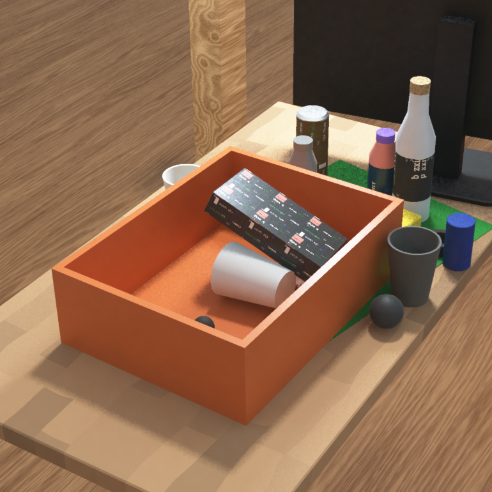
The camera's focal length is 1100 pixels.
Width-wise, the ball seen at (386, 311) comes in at 0.05 m.
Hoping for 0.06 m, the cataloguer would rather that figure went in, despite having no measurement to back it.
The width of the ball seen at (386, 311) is 0.05 m.
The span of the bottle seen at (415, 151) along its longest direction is 0.21 m.
